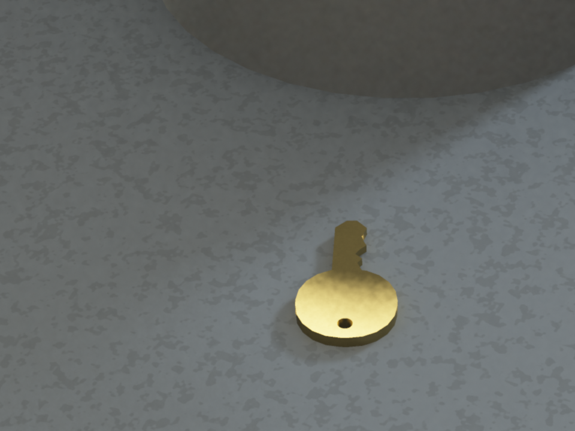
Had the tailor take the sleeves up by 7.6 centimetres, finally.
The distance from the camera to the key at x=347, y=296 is 53 centimetres.
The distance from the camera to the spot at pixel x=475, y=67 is 59 centimetres.
